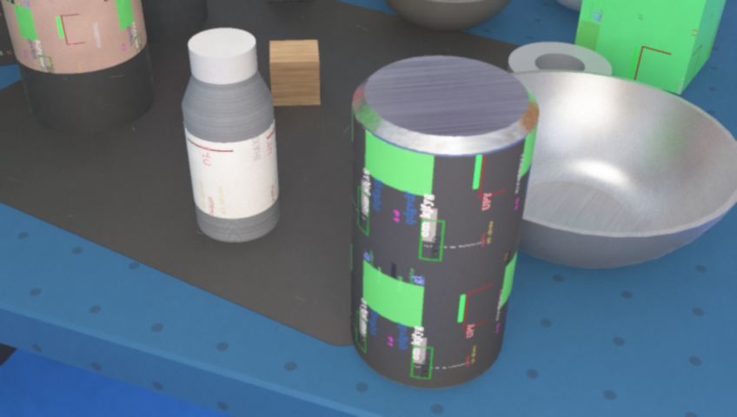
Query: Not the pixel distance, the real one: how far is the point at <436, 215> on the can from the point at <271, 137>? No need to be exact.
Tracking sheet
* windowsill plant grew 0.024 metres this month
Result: about 0.14 metres
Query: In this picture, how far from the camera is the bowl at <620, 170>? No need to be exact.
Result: about 0.46 metres
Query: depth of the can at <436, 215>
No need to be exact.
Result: about 0.28 metres
